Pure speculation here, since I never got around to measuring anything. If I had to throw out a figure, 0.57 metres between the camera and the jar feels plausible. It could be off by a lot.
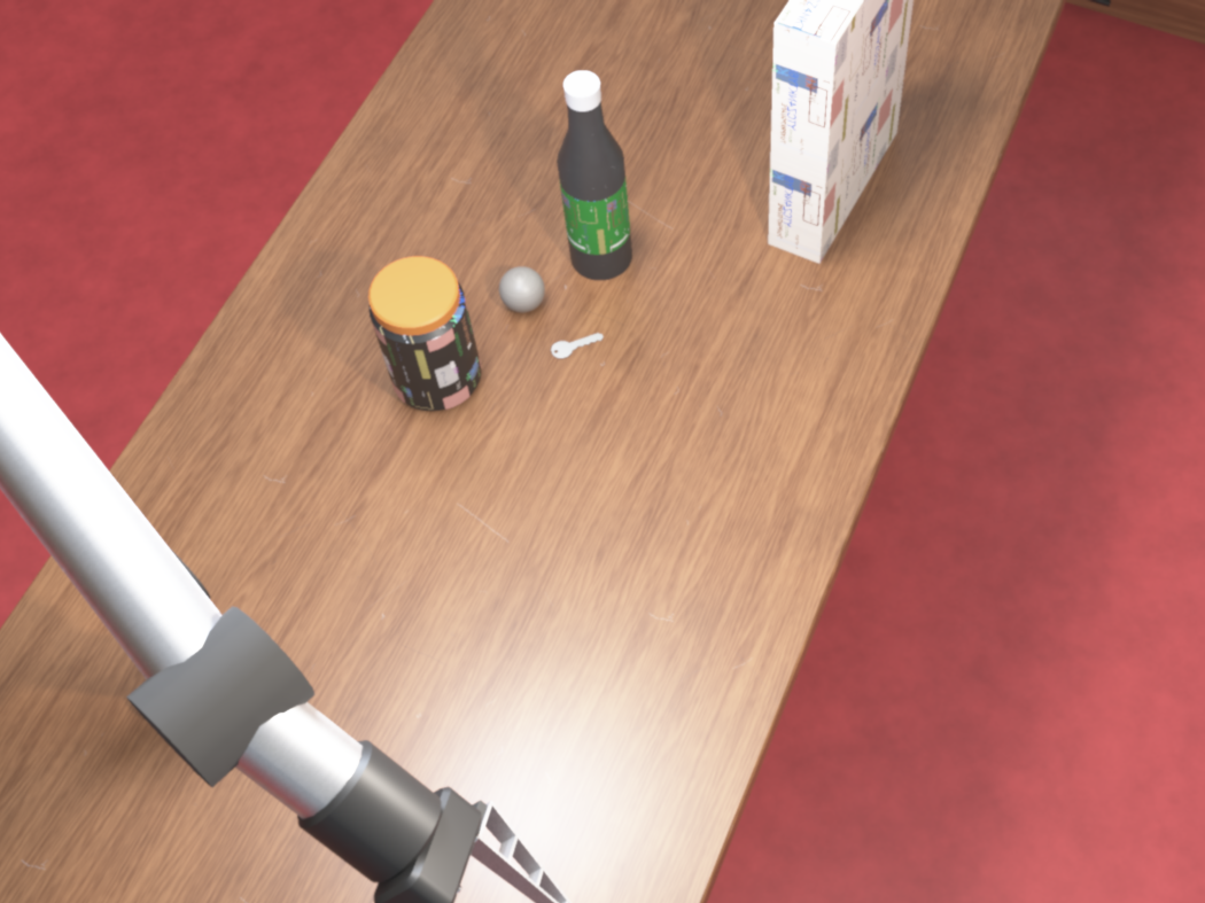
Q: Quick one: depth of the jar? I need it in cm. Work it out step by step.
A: Real span ≈ 14.1 cm
Opposite edges: (401, 259), (450, 406)
Span in pixels = sqrt((450 - 401)^2 + (406 - 259)^2) = 155 px
Focal length ≈ 1590 px
Depth = focal length * real span / span in pixels = 1590 * 14.1 / 155 = 144.6 cm
